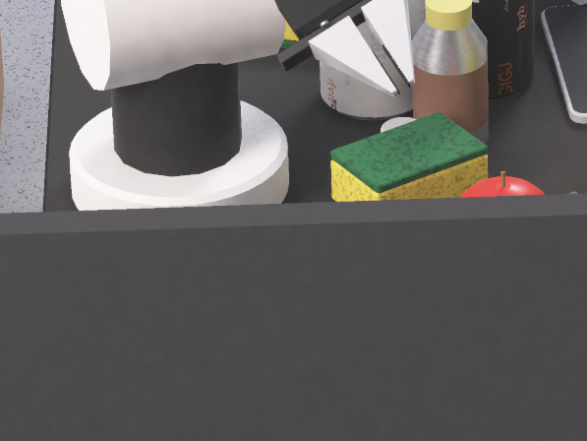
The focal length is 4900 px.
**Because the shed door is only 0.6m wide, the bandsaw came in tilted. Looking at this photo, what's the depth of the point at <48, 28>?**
Approx. 5.2m.

